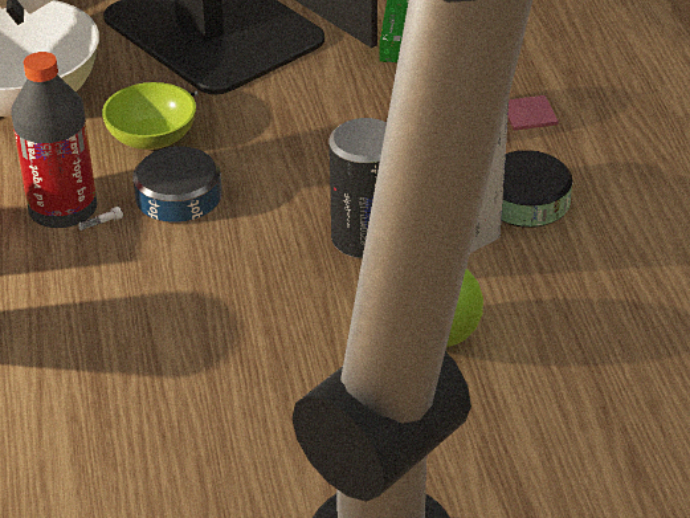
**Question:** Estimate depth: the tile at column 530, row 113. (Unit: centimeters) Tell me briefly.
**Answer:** Somewhere near 172 centimetres.

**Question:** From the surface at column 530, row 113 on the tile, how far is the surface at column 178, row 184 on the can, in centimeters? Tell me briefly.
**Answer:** 39 centimetres

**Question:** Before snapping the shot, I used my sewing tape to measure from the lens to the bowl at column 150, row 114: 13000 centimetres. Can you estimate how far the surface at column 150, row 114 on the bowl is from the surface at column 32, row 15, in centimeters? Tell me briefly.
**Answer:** About 19 centimetres.

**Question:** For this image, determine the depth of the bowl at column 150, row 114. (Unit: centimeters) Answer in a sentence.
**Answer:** Roughly 172 centimetres. The 13000 centimetres figure must have the wrong number or unit.

